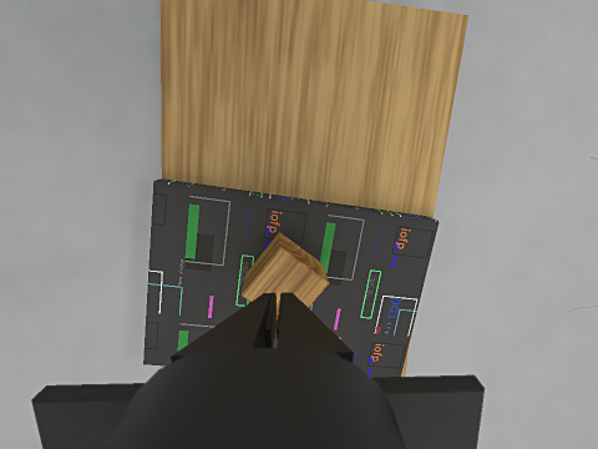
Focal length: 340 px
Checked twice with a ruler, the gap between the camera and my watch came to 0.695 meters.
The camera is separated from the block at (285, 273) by 0.206 meters.
